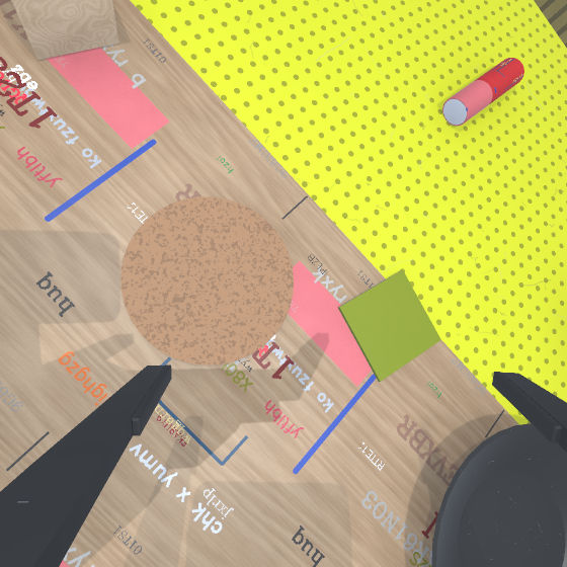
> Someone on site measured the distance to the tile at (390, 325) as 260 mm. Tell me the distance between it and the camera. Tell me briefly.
260 mm, as you mentioned.
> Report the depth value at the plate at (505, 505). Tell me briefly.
That's 260 mm.
